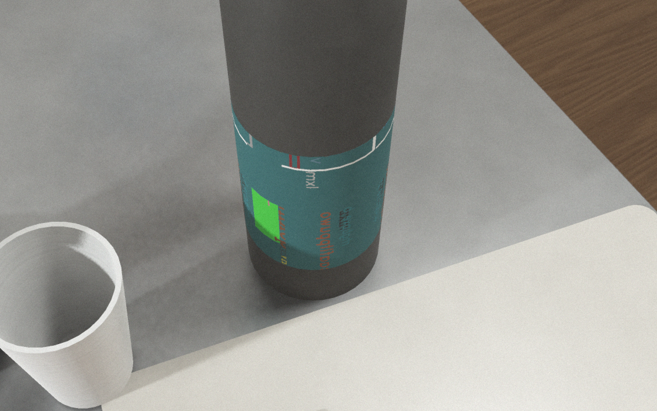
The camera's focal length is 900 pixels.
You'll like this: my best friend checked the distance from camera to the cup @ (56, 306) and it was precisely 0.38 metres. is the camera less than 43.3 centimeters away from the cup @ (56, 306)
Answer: Yep.
